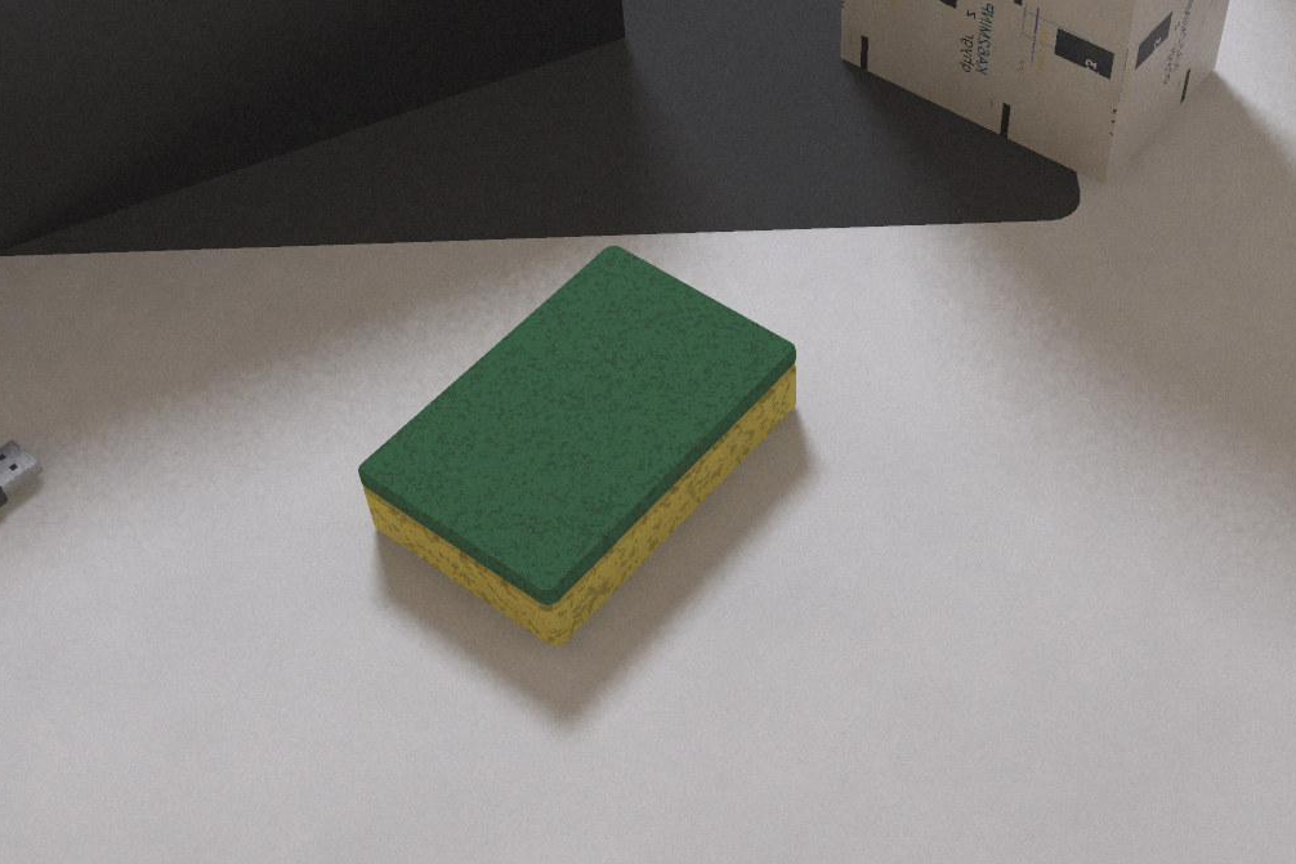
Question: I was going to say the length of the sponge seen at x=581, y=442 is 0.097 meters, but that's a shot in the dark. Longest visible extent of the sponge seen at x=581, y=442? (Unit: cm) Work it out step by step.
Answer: Depth ≈ 50.3 cm
Edges: (443, 572), (712, 298)
Span in the image = √((712 - 443)² + (572 - 298)²) = 384 px
Focal length ≈ 1900 px
Actual span = depth × span in the image / focal length = 50.3 × 384 / 1900 = 10.2 cm
